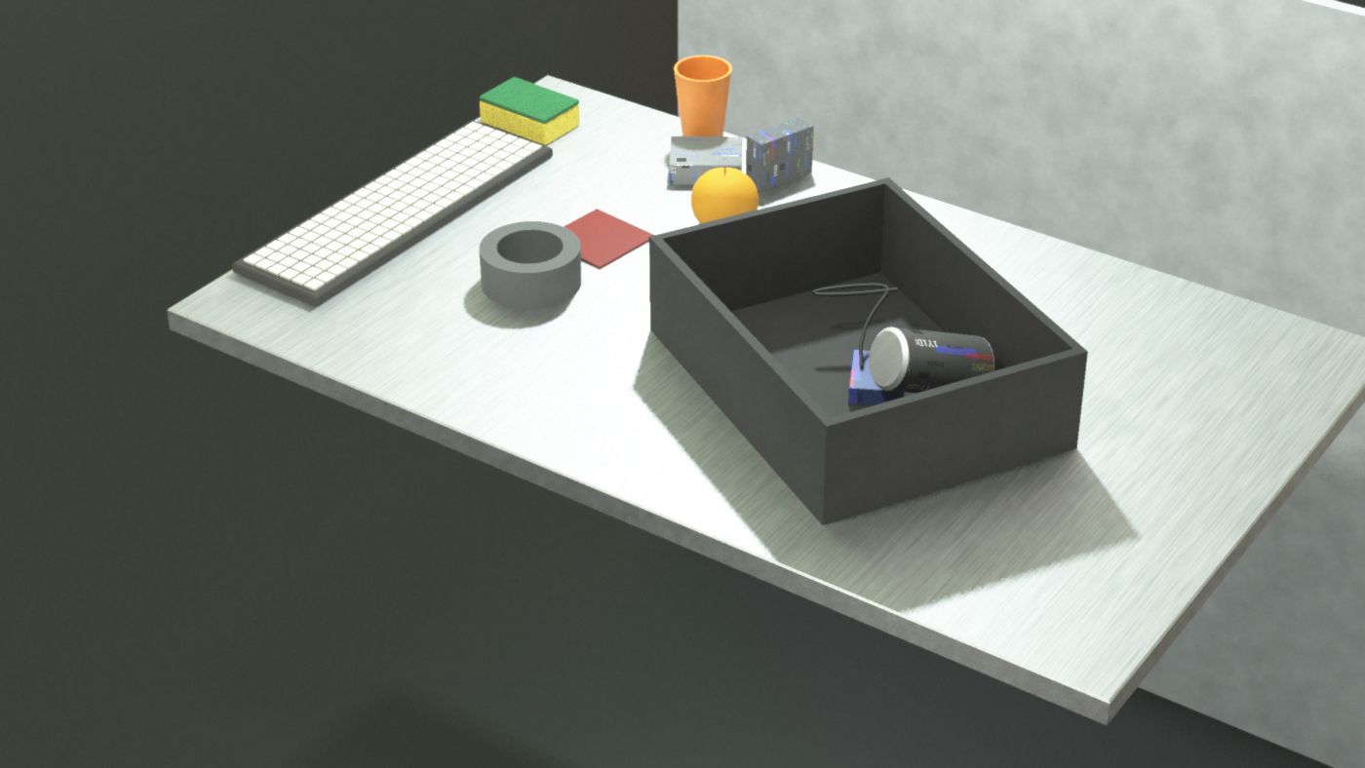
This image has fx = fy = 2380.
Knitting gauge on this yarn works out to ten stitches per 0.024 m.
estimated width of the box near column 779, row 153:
0.09 m
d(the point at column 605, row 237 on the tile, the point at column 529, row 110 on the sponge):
0.28 m
